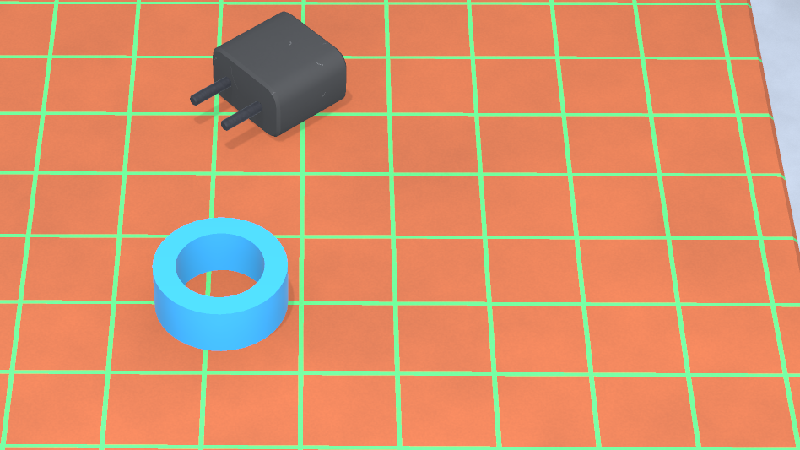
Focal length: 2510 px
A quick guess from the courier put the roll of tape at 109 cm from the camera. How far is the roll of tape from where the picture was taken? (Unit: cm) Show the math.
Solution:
Real span ~ 4.7 cm
Edge pixels: (154, 284), (287, 284)
Apparent span = 287 - 154 = 133 px
Distance from the camera = focal length * real span / apparent span = 2510 * 4.7 / 133 = 88.7 cm
